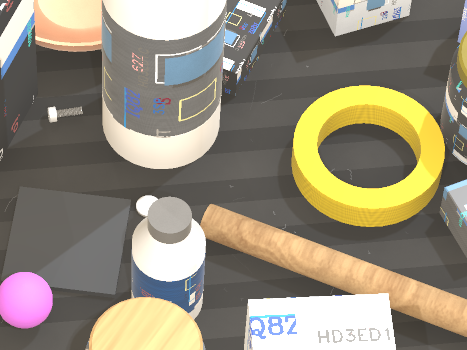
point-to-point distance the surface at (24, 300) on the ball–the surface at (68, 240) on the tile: 0.08m
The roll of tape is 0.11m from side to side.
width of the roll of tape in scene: 0.11m
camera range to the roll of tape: 1.74m
